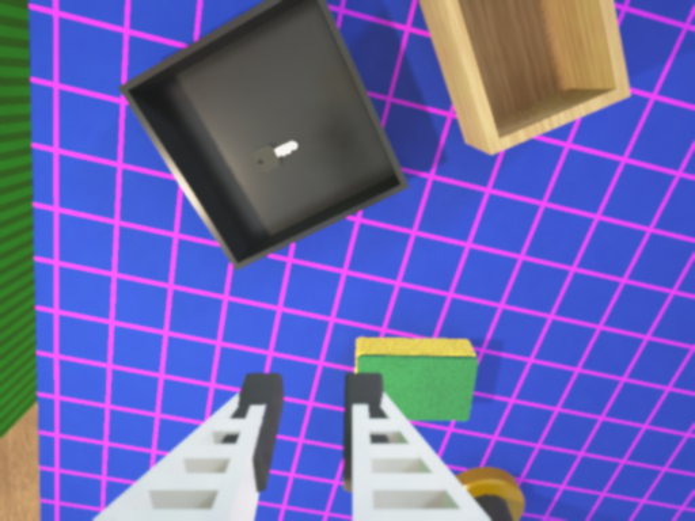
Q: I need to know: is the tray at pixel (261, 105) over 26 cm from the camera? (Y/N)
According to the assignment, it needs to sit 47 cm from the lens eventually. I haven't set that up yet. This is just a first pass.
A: Y
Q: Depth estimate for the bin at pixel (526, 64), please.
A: 34 cm
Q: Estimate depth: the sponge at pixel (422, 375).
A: 41 cm
